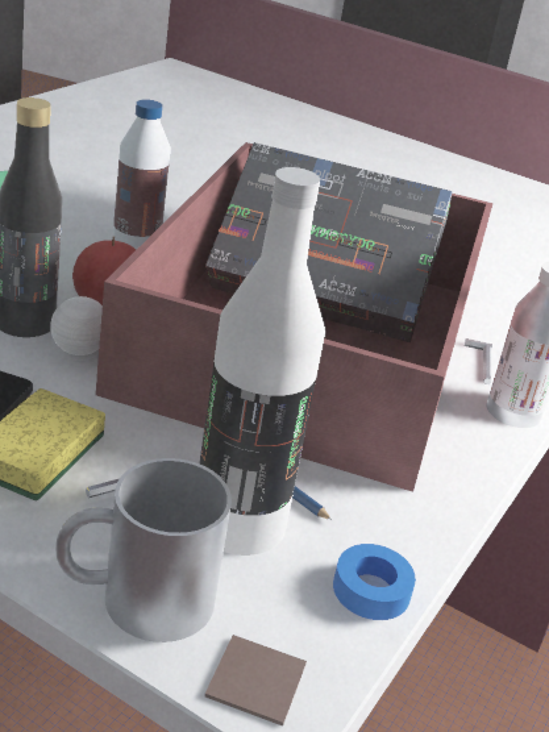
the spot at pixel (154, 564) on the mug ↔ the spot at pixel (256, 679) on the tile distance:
11 cm.
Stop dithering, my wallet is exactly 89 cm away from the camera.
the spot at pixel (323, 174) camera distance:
113 cm.
